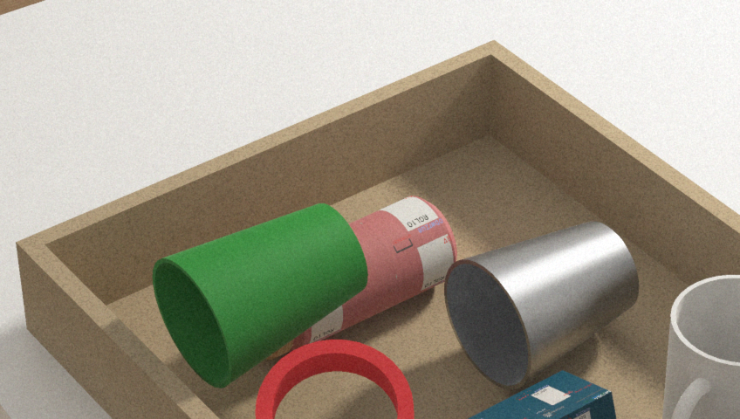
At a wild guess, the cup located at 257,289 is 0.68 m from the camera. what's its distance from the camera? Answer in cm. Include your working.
Physical size ≈ 7.6 cm
Edge pixels: (243, 229), (283, 345)
Apparent size = sqrt((283 - 243)^2 + (345 - 229)^2) = 123 px
Focal length ≈ 2440 px
Depth = focal length * physical size / apparent size = 2440 * 7.6 / 123 = 150.8 cm
